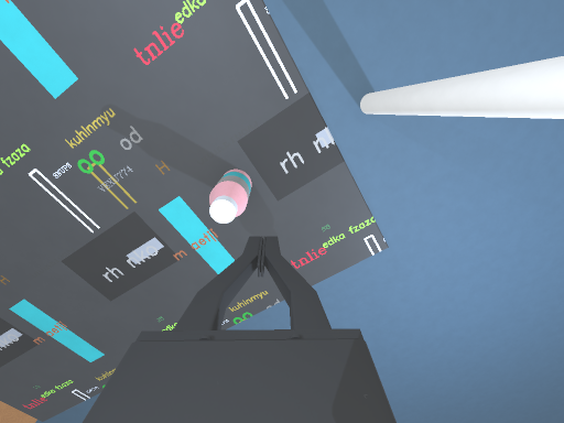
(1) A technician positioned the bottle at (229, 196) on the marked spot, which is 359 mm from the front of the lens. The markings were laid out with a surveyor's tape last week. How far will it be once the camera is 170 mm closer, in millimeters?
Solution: It works out to 189 mm.
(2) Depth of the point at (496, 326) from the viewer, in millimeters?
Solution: The point at (496, 326) is at a depth of 2263 mm.
